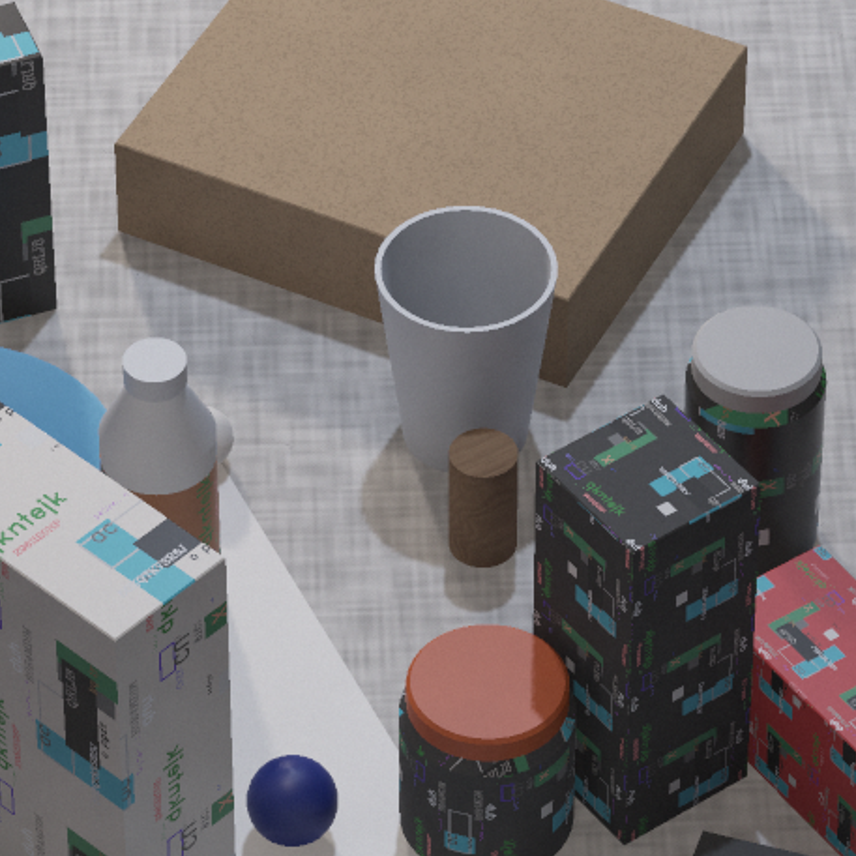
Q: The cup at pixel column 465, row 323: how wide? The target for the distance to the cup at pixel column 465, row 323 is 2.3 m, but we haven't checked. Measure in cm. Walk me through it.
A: Distance ≈ 311.8 cm
Edge pixels: (388, 349), (548, 321)
Span in the image = sqrt((548 - 388)^2 + (349 - 321)^2) = 162 px
Focal length ≈ 6460 px
Actual span = distance * span in the image / focal length = 311.8 * 162 / 6460 = 7.8 cm
